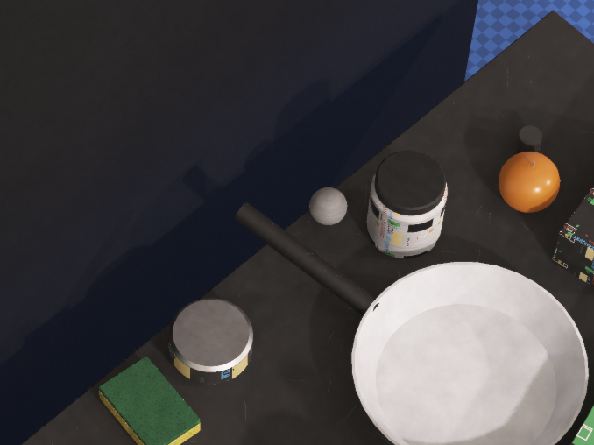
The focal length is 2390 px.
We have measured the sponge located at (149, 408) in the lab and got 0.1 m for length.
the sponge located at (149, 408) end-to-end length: 0.1 m
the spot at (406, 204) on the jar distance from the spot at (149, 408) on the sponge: 0.3 m
